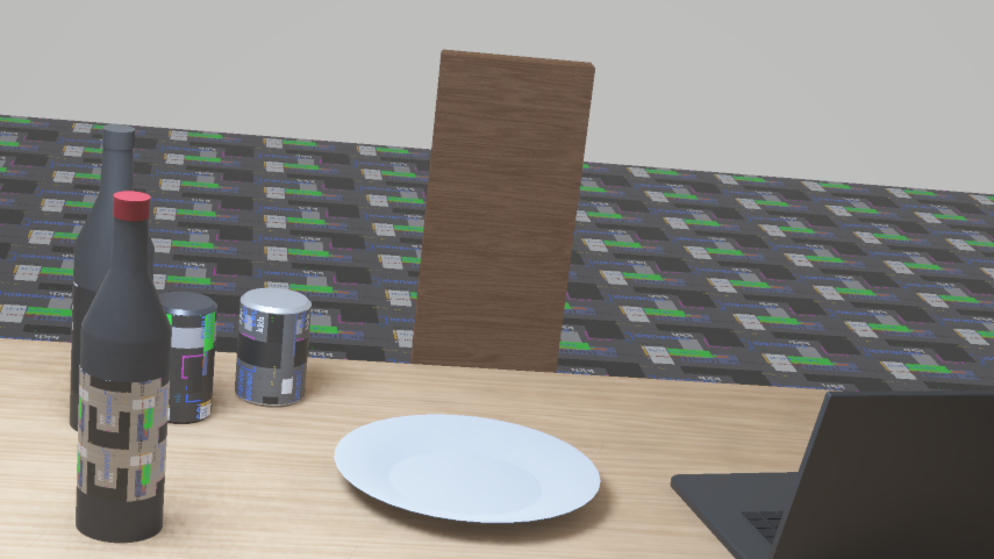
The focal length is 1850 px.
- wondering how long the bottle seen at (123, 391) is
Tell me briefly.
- I'd put the bottle seen at (123, 391) at 1 foot.
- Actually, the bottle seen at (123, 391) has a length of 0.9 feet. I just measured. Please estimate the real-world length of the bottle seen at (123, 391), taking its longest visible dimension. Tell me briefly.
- I'll go with the given 0.9 feet.
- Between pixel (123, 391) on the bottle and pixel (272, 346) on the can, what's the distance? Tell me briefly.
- 1.1 feet
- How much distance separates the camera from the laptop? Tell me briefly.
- That's 4.8 feet.
